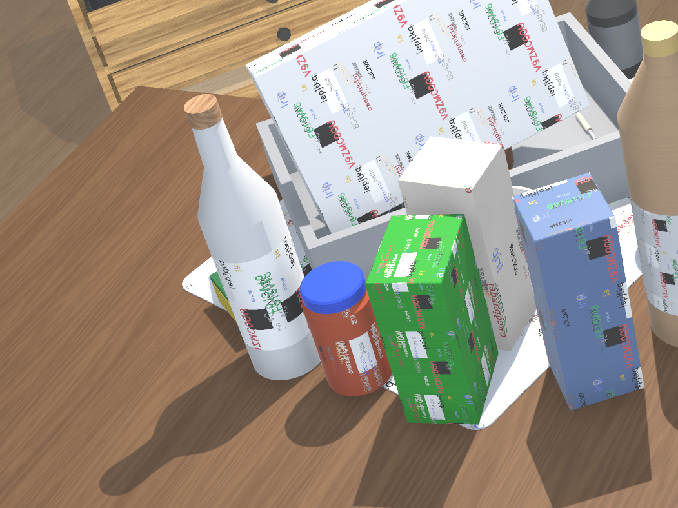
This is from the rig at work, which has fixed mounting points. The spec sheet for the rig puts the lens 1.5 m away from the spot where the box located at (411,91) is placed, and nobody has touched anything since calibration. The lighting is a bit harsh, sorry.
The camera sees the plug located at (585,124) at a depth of 1.7 m.
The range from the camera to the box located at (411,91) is 1.5 m.
